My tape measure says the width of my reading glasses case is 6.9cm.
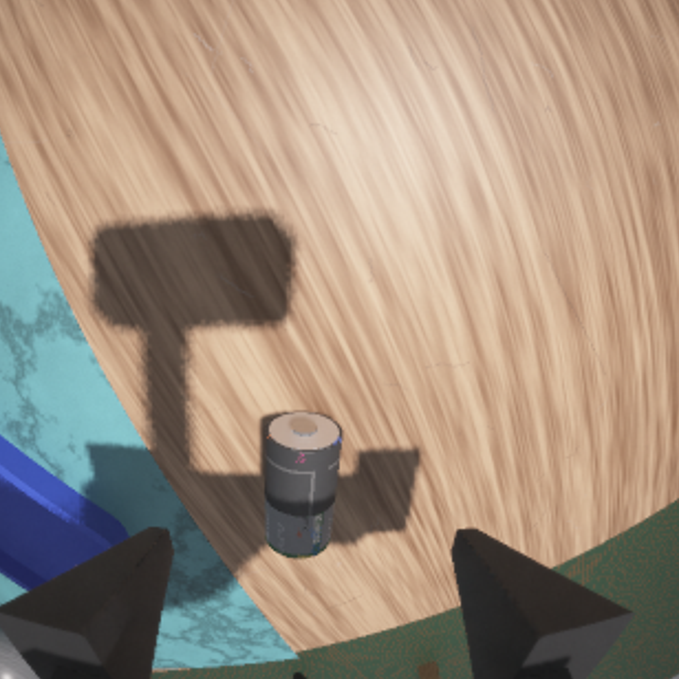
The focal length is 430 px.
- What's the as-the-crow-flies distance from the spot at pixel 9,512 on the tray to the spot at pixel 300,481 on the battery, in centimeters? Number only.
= 16.3
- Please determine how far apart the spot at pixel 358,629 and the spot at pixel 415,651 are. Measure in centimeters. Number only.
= 171.7
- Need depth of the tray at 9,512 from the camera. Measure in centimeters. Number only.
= 16
